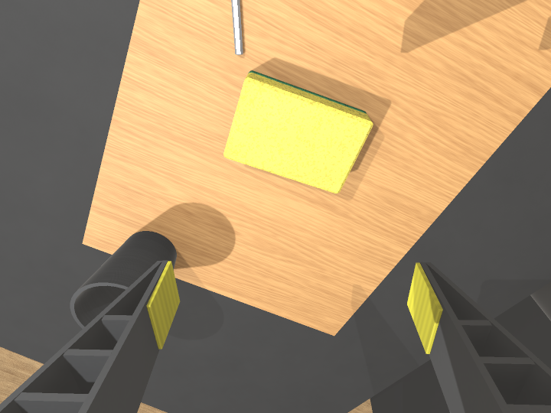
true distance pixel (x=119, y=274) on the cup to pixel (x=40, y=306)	18.6cm
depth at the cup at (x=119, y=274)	25.3cm
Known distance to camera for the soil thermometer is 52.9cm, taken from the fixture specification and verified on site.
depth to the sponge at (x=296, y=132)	23.4cm
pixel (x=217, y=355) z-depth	40cm
